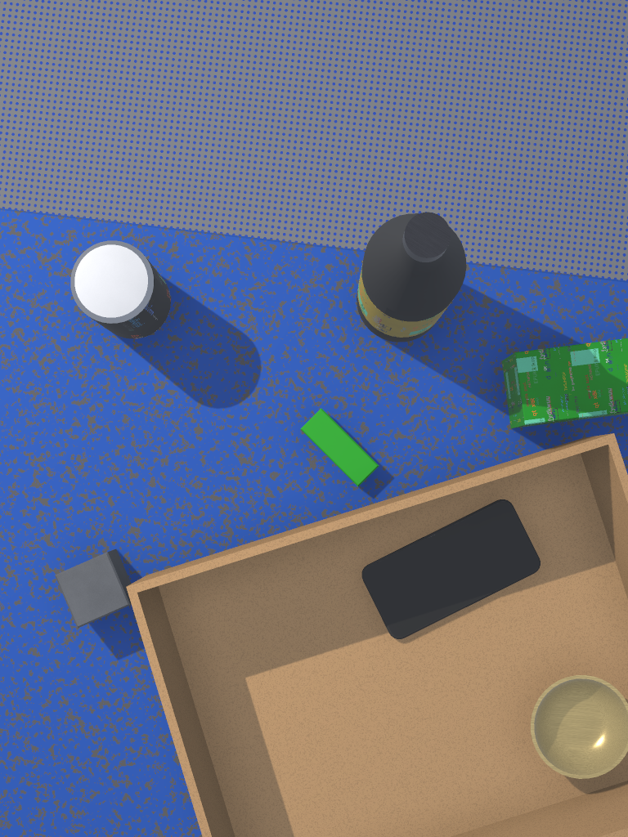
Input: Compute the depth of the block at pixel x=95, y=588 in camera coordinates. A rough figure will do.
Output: 42 inches
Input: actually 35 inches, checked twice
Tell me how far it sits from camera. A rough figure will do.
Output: 35 inches
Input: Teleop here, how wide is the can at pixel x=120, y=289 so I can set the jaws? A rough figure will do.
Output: 2 inches
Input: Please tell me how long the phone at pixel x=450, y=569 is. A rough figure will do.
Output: 5 inches
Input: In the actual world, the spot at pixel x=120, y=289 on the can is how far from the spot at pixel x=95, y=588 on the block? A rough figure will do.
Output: 8 inches
